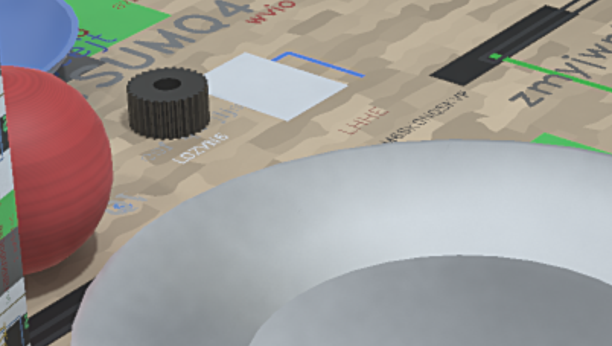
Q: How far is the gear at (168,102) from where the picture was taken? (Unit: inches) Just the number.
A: 33.2
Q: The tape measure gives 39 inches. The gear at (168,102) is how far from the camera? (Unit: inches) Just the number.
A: 39
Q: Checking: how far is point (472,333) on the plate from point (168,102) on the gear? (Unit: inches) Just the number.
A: 9
